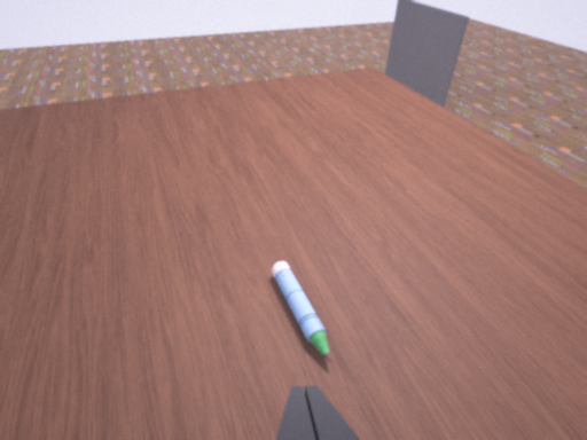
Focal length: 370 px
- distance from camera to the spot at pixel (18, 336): 13 inches
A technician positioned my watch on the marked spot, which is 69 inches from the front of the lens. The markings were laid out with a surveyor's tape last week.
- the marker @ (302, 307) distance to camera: 13 inches
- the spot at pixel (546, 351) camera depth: 13 inches
